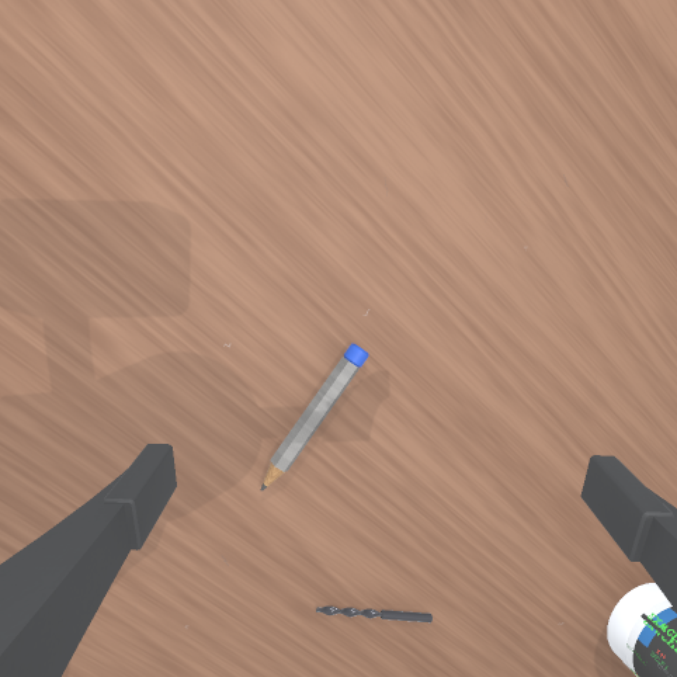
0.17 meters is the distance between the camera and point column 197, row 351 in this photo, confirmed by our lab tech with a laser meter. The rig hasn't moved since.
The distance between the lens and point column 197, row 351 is 0.17 meters.
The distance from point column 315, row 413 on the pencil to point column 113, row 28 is 0.148 meters.
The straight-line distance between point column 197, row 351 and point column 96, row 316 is 0.037 meters.
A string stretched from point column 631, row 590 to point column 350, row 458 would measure 0.167 meters.
